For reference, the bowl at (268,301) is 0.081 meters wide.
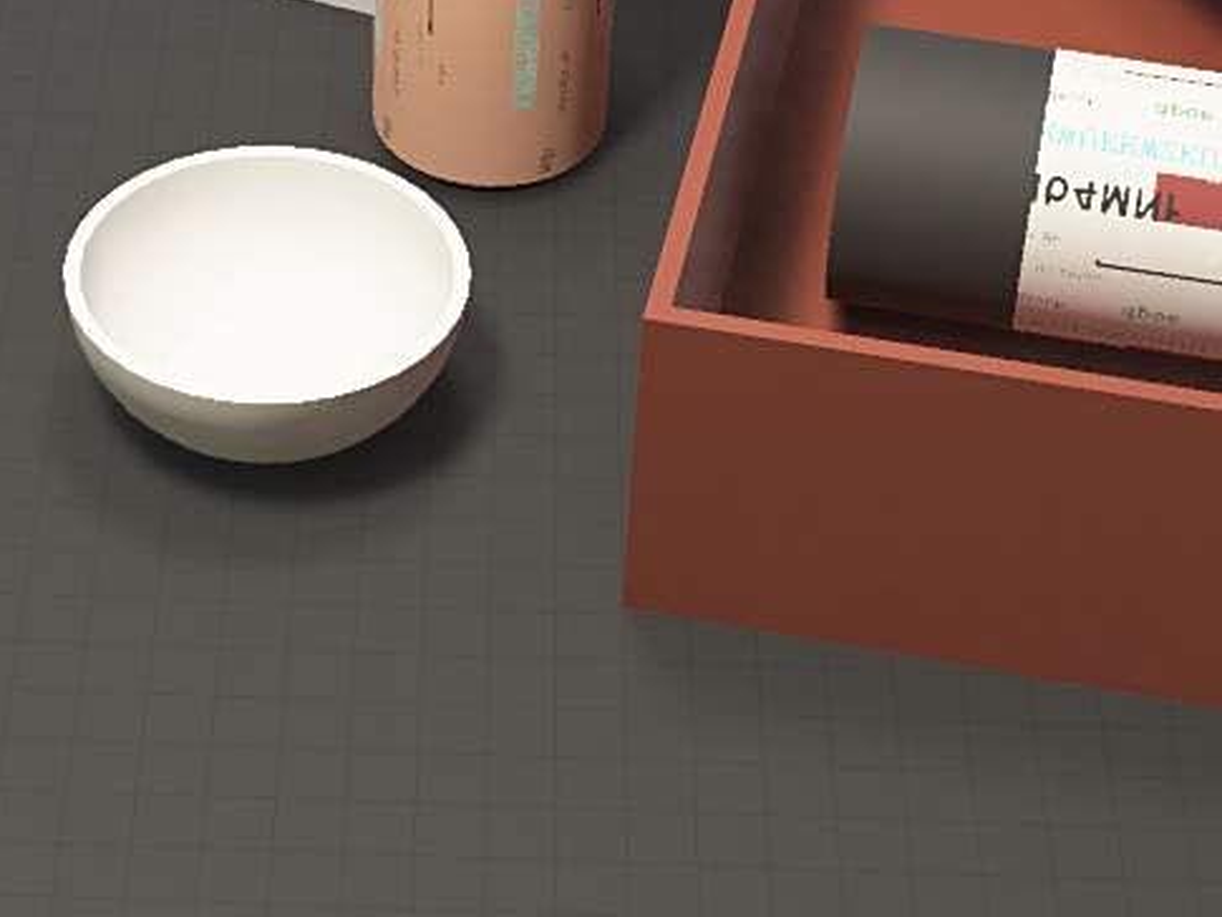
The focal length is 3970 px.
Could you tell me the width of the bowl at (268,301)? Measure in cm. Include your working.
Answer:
Real size = 8.1 cm, as given
Answer: 8.1 cm
